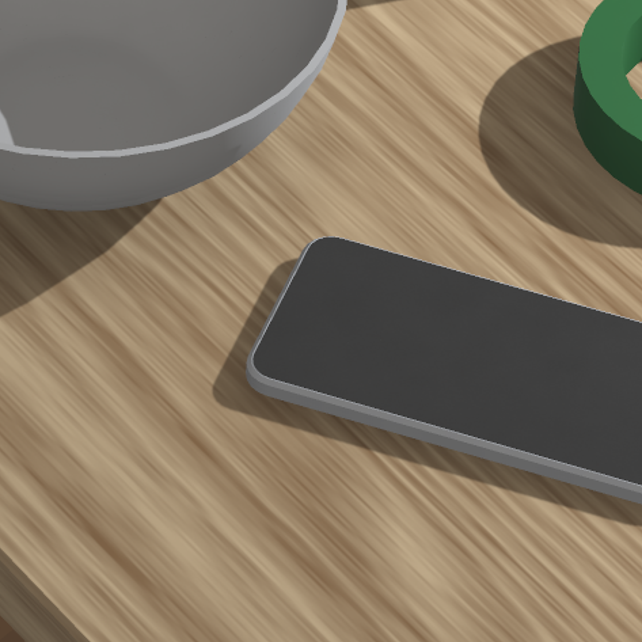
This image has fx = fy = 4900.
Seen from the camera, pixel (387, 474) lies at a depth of 159 cm.
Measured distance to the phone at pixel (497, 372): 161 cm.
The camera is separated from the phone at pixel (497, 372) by 161 cm.
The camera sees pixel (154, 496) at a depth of 157 cm.
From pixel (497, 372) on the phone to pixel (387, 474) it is 5 cm.
